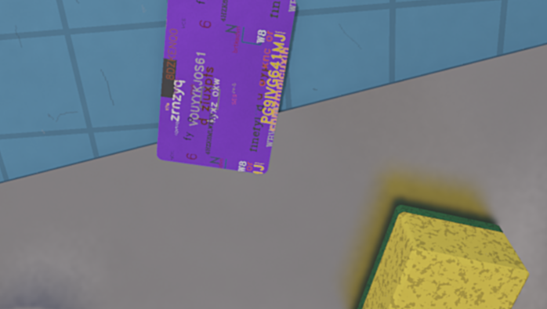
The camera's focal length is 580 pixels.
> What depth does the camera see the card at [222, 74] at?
Measured from the camera, the card at [222, 74] is 10.1 inches away.
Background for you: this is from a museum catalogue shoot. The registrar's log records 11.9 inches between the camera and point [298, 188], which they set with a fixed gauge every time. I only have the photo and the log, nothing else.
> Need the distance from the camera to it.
Relative to the camera, point [298, 188] sits at a depth of 11.9 inches.
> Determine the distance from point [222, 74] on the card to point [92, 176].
Taking depth into account, point [222, 74] on the card and point [92, 176] are 3.5 inches apart.
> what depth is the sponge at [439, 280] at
The sponge at [439, 280] has a depth from the camera of 10.8 inches.
